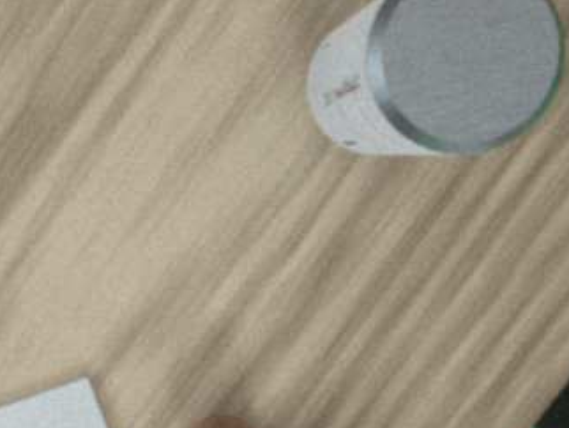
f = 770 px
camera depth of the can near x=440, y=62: 27 cm
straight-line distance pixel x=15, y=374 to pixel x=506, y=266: 25.3 cm
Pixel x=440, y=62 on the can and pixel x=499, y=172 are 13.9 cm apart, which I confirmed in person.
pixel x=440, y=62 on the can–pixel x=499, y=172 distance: 13.9 cm
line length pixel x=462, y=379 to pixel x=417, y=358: 2.4 cm
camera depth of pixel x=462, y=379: 38.8 cm
